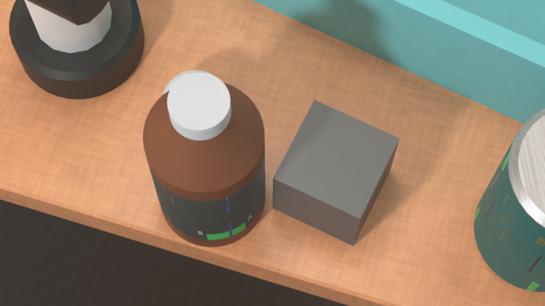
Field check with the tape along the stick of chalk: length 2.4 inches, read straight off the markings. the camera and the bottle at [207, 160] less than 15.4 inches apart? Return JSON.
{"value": false}
